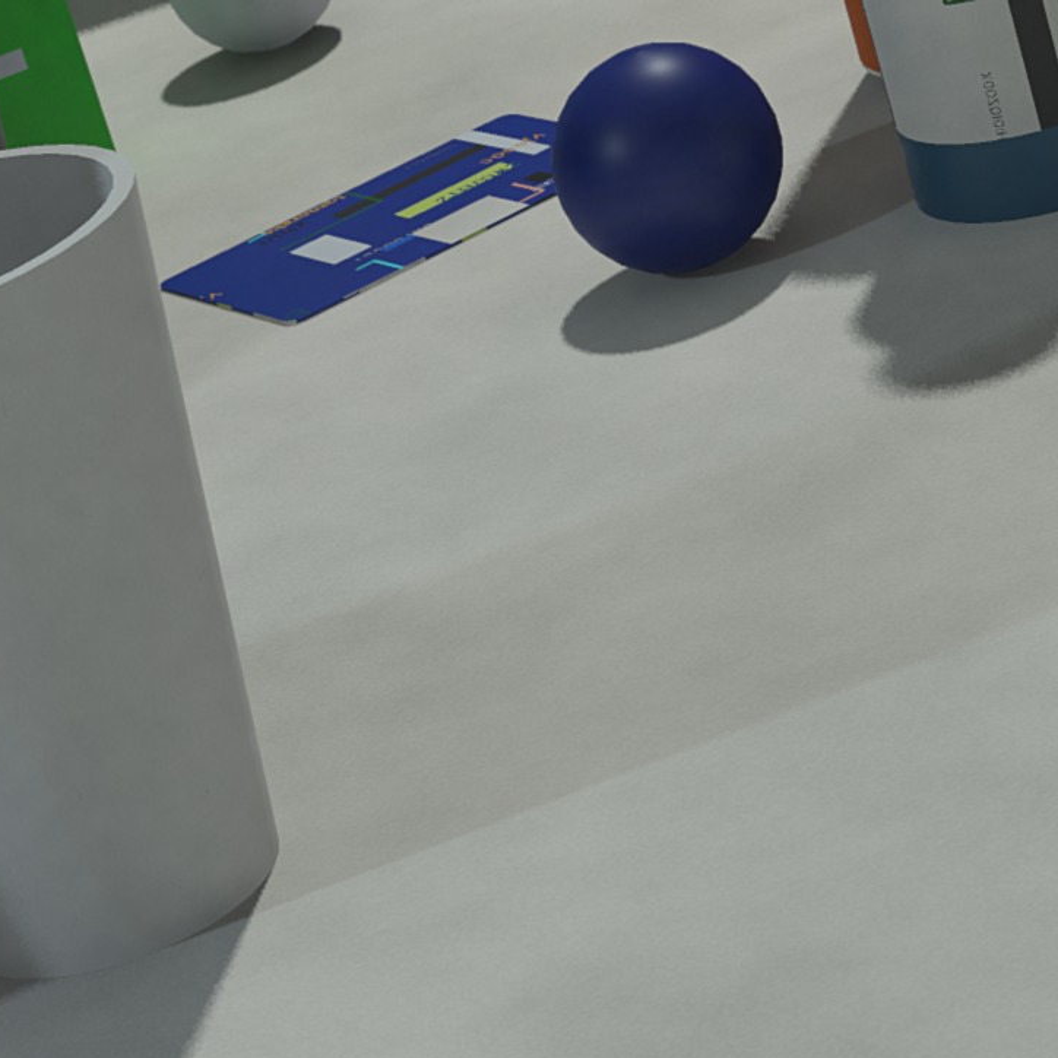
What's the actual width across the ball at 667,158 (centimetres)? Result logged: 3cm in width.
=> 3
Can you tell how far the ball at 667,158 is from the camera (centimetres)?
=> 63
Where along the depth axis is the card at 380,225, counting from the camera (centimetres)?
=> 70.5
